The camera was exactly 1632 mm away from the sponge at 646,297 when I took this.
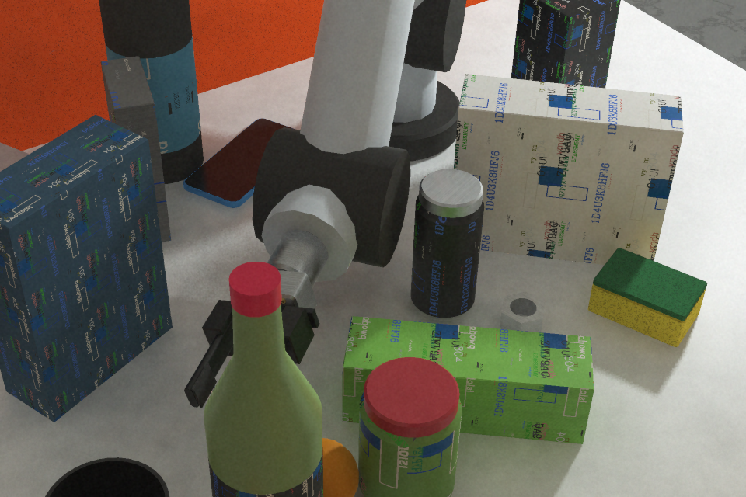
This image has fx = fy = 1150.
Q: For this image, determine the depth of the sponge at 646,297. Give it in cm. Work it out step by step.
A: Depth ~ 163.2 cm (from the question)
Answer: 163.2 cm
